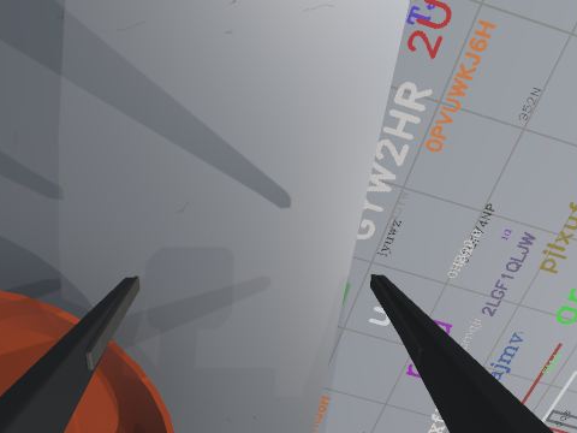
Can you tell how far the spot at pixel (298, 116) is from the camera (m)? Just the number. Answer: 0.147
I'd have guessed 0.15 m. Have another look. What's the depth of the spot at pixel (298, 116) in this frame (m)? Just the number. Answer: 0.147
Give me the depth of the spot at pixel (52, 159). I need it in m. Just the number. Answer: 0.148
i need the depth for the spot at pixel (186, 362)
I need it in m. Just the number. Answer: 0.18
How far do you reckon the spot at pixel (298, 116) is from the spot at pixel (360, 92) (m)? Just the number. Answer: 0.023
